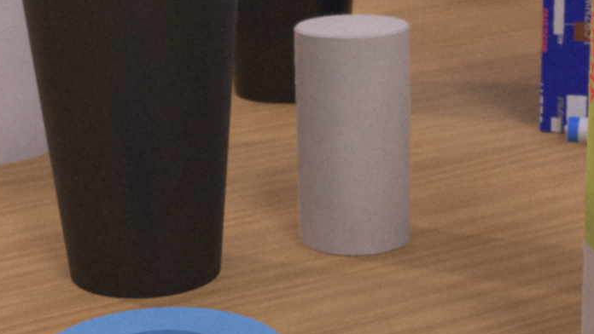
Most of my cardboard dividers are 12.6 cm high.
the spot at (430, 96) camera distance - 68.2 cm
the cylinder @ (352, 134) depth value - 46 cm
